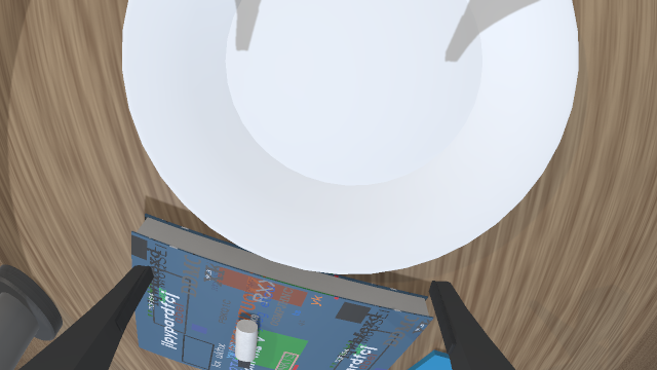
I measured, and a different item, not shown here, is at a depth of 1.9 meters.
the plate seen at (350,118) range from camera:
0.149 meters
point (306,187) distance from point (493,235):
0.114 meters
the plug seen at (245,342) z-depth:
0.188 meters
